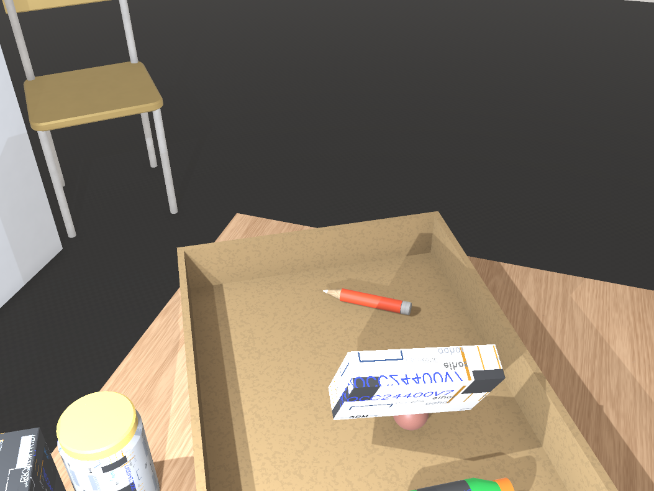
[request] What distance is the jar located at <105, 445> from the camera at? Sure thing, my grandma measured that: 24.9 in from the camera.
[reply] 24.9 in from the camera.
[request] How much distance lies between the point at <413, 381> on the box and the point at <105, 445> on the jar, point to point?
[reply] Straight line: 12.1 in.
